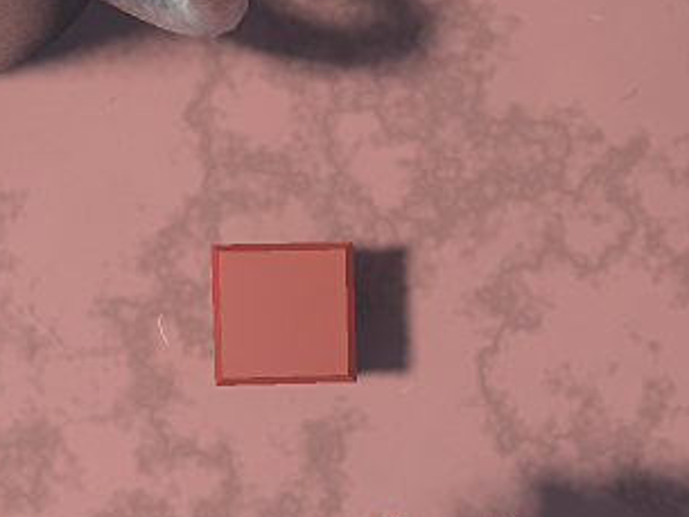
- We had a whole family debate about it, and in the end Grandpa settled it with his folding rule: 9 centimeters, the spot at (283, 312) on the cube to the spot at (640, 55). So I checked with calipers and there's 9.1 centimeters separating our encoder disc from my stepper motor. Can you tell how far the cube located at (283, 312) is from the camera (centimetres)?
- In camera coordinates, the cube located at (283, 312) has a depth of 18.8 centimeters.
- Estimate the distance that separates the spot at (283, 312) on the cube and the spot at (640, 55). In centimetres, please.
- Straight-line distance, the spot at (283, 312) on the cube to the spot at (640, 55): 9 centimeters.
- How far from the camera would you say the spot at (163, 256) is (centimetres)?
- Relative to the camera, the spot at (163, 256) sits at a depth of 21.2 centimeters.
